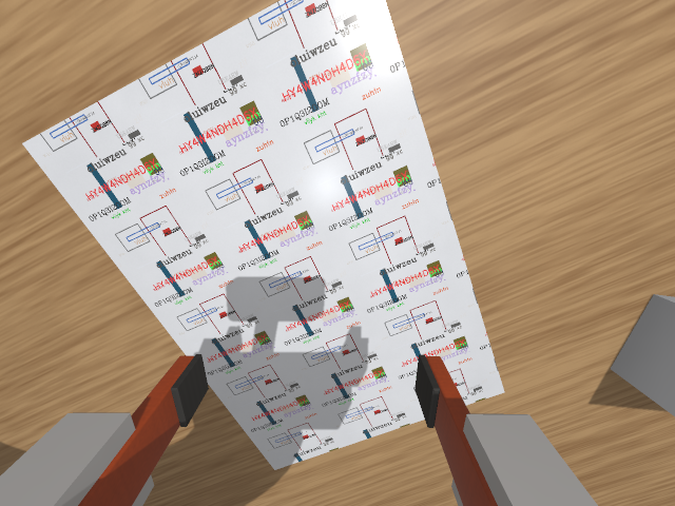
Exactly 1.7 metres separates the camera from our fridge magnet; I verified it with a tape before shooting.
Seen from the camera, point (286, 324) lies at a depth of 0.191 metres.
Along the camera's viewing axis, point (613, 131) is 0.154 metres out.
